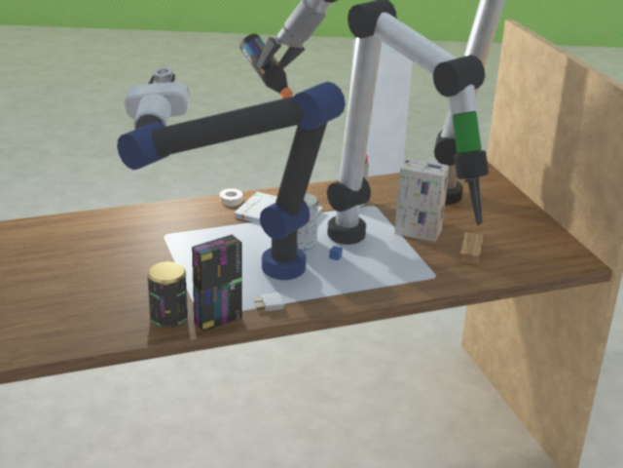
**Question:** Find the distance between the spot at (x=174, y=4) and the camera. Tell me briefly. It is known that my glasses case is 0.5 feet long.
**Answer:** The z-distance from the camera to the spot at (x=174, y=4) is 17.6 feet.

